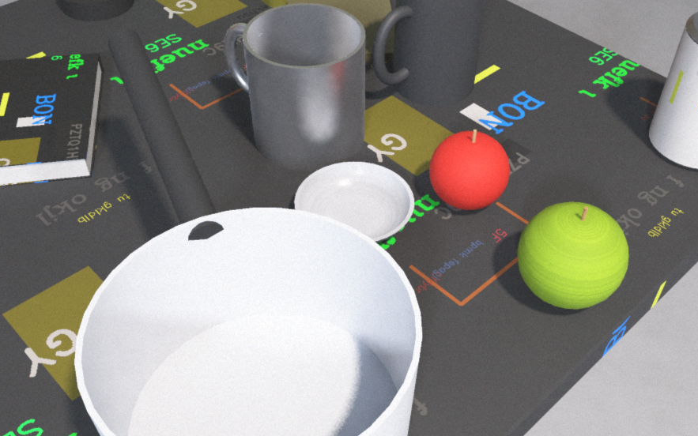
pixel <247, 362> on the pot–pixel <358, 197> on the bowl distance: 165 mm
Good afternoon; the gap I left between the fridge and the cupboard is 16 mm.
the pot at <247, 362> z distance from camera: 478 mm
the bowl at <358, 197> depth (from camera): 585 mm
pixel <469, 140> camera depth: 552 mm
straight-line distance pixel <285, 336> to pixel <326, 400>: 55 mm
